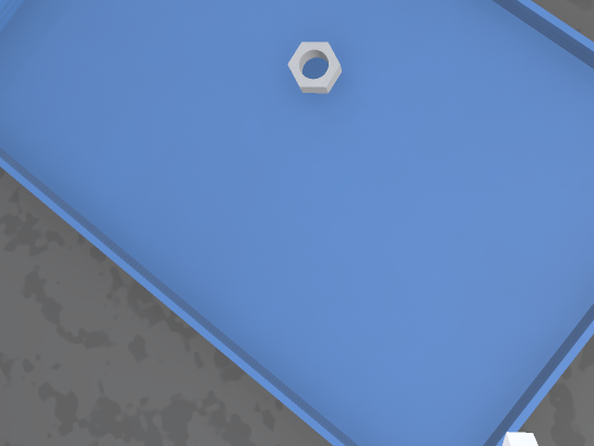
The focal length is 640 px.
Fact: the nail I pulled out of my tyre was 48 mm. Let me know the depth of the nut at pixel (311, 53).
225 mm

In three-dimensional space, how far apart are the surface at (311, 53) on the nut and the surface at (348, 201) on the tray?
54 mm

